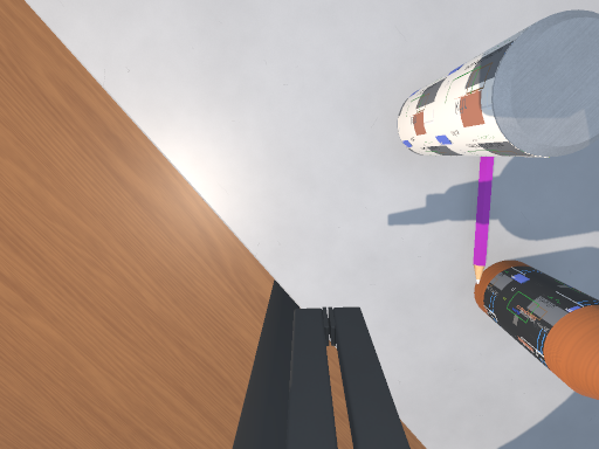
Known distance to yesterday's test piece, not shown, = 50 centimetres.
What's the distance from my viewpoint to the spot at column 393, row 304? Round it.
Around 28 centimetres.
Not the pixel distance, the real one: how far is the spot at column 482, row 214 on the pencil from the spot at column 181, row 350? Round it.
Around 113 centimetres.
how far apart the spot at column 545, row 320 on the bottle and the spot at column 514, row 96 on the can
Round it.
Around 16 centimetres.
